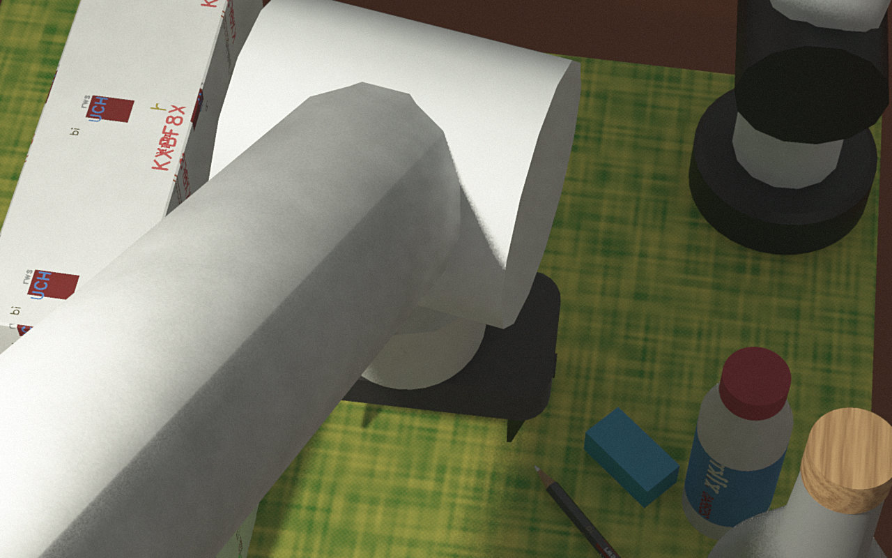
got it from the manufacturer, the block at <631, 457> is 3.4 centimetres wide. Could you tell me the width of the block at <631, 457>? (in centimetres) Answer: 3.4
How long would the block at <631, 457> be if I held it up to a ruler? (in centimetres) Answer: 6
